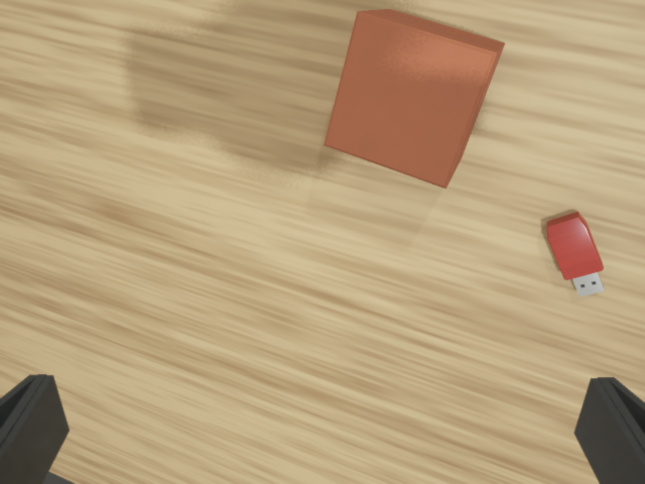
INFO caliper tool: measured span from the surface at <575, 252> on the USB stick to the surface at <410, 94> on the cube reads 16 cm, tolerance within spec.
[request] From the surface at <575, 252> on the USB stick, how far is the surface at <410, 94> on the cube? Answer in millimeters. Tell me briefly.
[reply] It's 160 millimeters.
